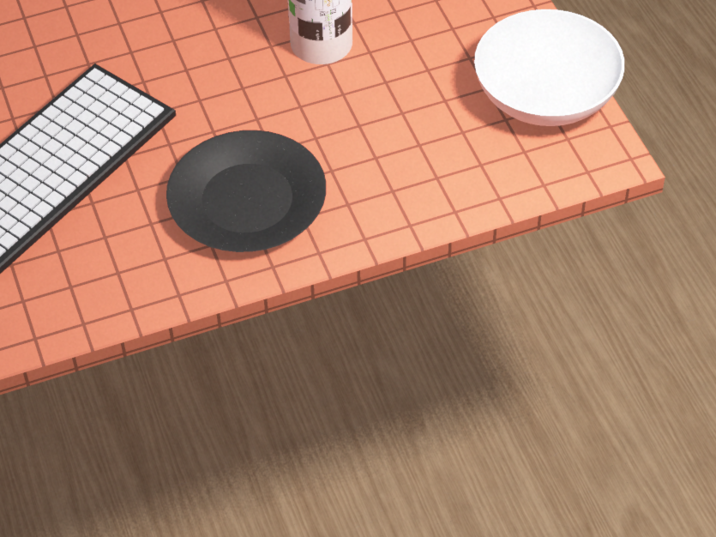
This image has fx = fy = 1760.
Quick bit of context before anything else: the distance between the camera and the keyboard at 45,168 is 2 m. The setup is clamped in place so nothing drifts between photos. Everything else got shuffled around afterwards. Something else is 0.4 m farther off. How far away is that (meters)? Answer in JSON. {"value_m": 2.4}
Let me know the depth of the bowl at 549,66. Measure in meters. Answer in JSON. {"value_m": 2.1}
